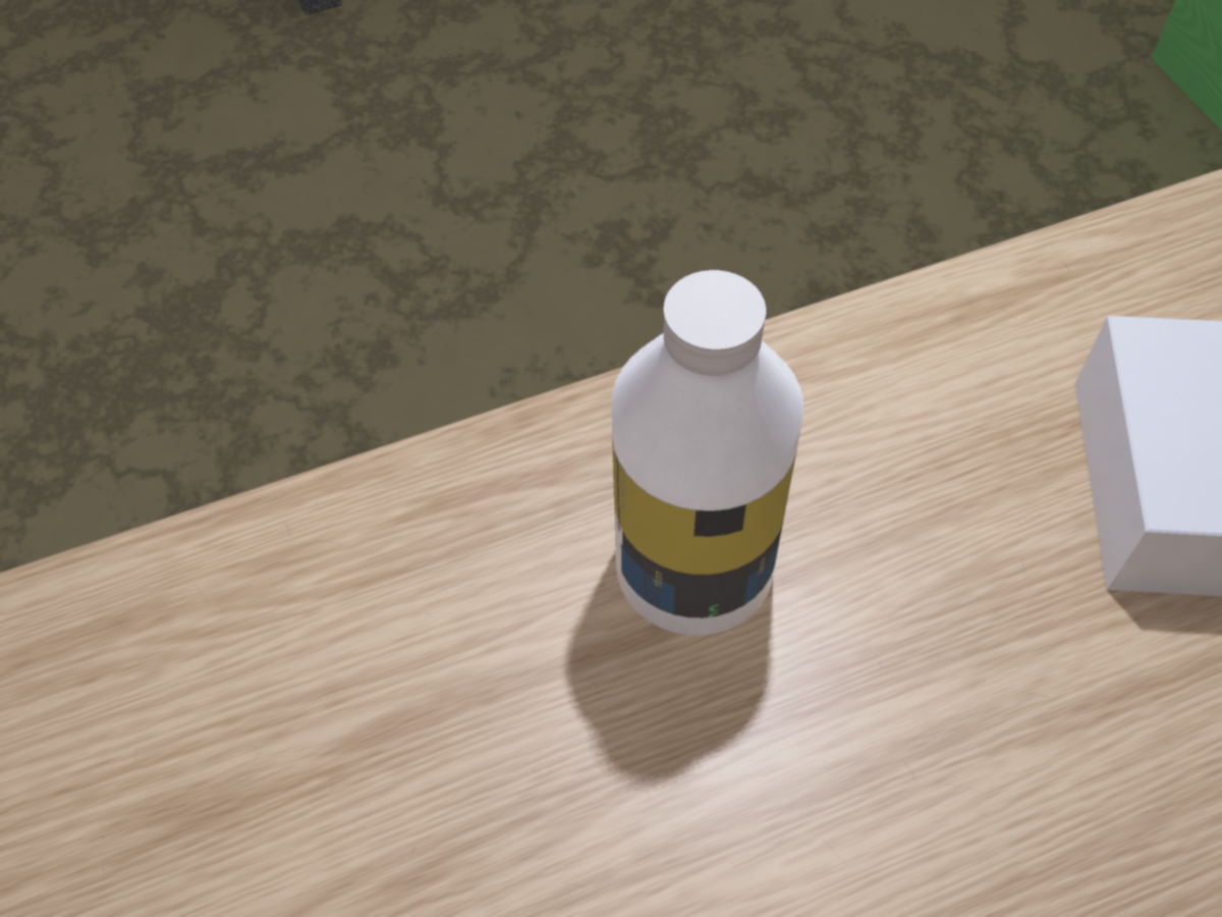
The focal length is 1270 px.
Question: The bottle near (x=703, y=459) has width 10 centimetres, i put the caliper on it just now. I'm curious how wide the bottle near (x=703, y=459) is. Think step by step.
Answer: Real span ≈ 10.0 cm, as given
There's nothing to calculate: the width is 10.0 cm.
